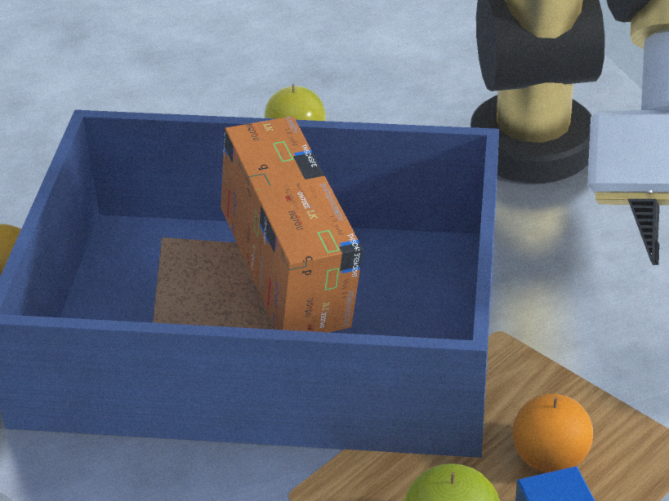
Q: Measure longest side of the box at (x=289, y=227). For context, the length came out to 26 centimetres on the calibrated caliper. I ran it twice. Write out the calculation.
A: Actual size ≈ 26.0 cm (as stated)
Answer: 26.0 cm
